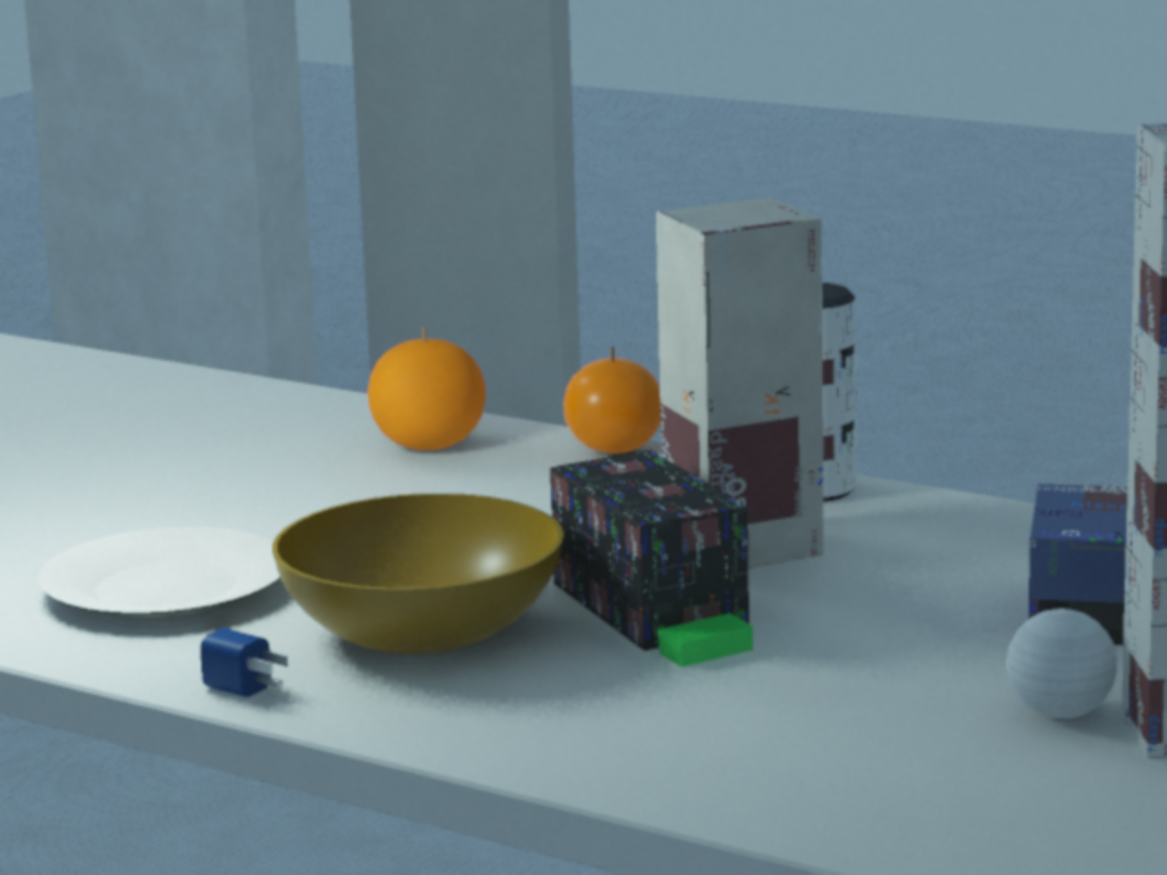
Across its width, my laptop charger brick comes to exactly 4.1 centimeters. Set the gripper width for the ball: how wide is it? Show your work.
Depth ≈ 149.9 cm
Endpoints: (1007, 663), (1116, 663)
Span in the image = 1116 − 1007 = 109 px
Focal length ≈ 2910 px
Actual span = depth × span in the image ÷ focal length = 149.9 × 109 ÷ 2910 = 5.6 cm
